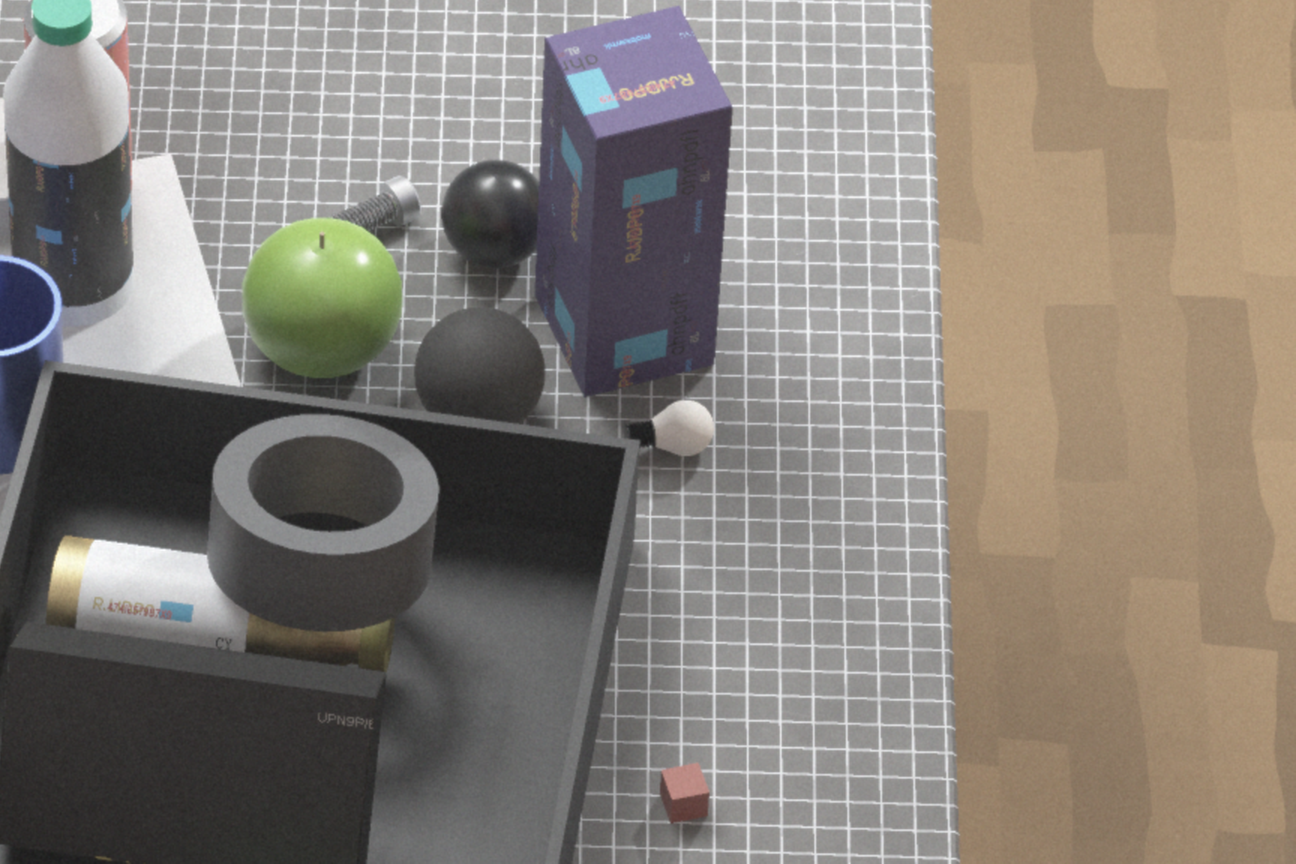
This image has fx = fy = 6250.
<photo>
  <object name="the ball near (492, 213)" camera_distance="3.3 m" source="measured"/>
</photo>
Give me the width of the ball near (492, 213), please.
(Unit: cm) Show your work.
Distance = 330.0 cm (your figure)
Edge pixels: (441, 213), (537, 213)
Size in the image = 537 − 441 = 96 px
Real size = distance × size in the image / focal length = 330.0 × 96 / 6250 = 5.1 cm
